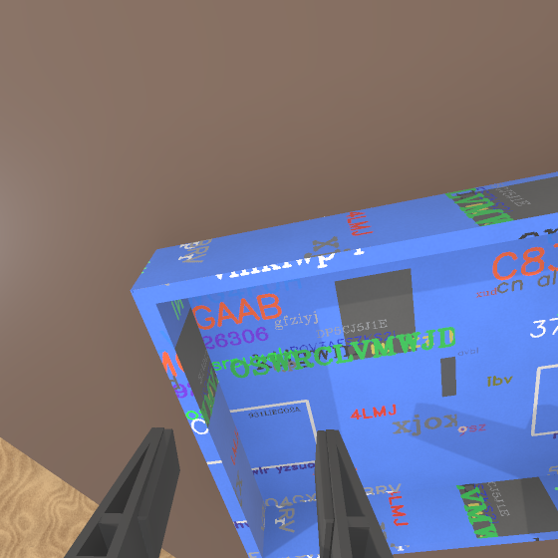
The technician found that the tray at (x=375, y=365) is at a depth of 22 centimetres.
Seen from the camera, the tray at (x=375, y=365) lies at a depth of 22 centimetres.
